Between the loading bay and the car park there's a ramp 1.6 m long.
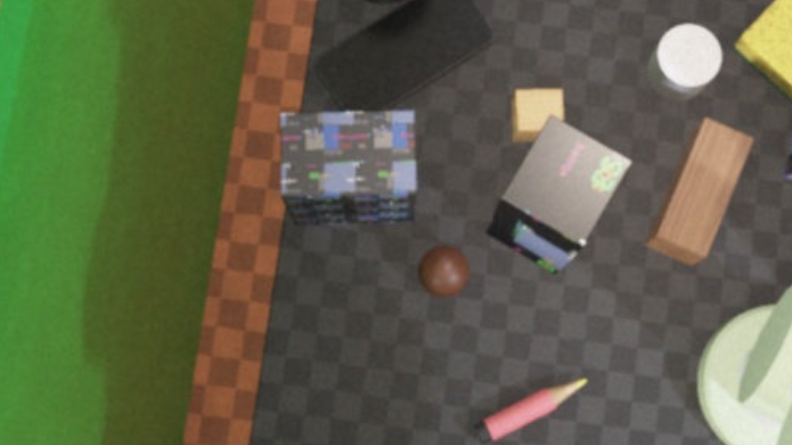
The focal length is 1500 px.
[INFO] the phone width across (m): 0.07
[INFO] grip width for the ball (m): 0.04
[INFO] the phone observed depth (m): 1.3
